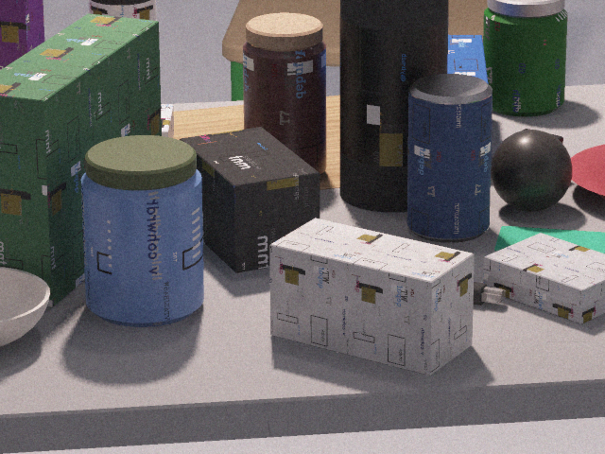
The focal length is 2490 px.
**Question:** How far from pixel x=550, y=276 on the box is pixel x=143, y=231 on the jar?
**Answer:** 0.3 metres.

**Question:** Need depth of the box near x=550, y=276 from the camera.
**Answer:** 1.84 metres.

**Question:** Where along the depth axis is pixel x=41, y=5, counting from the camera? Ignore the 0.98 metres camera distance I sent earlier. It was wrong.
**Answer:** 2.2 metres.

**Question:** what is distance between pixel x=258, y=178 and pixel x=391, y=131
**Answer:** 0.15 metres.

